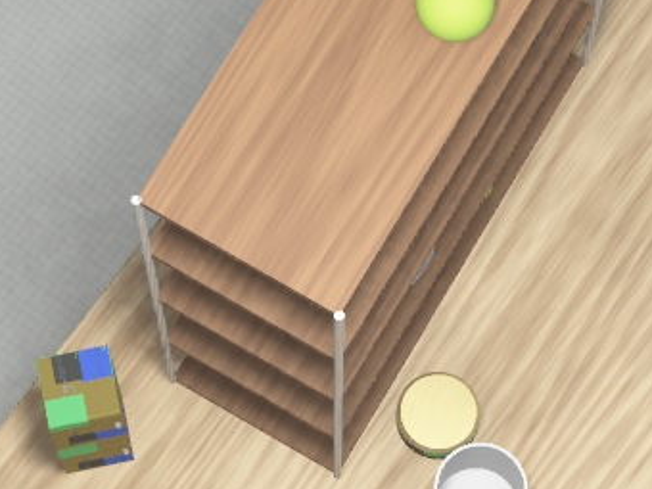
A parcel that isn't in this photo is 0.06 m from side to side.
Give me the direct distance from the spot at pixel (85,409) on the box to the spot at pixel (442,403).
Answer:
0.39 m
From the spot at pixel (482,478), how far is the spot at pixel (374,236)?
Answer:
0.65 m
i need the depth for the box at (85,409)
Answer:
2.98 m
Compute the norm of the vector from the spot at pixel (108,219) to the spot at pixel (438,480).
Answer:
1.1 m
